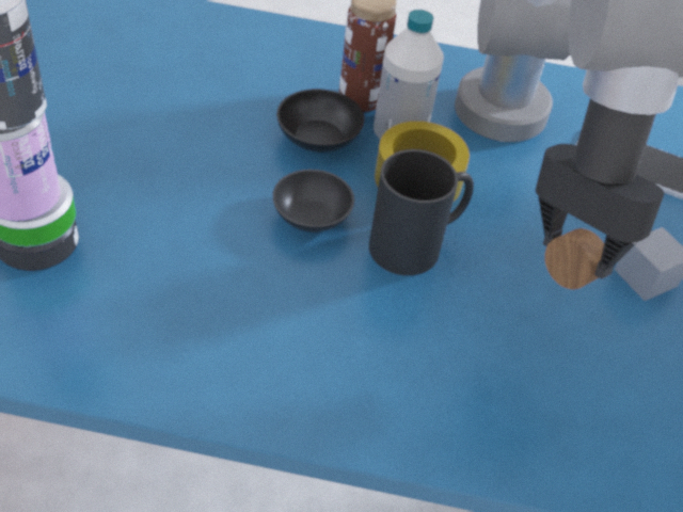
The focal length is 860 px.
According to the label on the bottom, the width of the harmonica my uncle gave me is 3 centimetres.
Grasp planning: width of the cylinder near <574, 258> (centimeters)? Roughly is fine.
6 centimetres.

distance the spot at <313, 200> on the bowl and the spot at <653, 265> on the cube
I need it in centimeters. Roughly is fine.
38 centimetres.

